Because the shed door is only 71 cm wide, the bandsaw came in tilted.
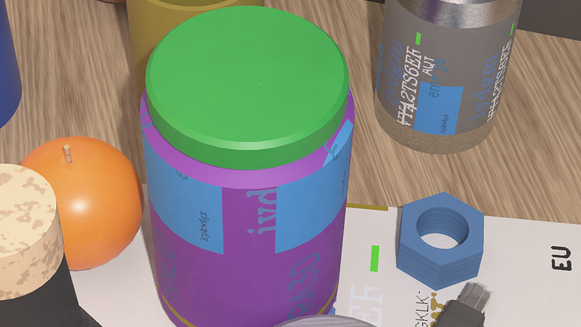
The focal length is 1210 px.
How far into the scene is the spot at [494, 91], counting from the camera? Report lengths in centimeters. Approx. 60.1 cm
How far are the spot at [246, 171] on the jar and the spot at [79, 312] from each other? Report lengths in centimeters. Approx. 12.7 cm
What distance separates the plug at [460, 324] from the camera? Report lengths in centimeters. Approx. 53.7 cm
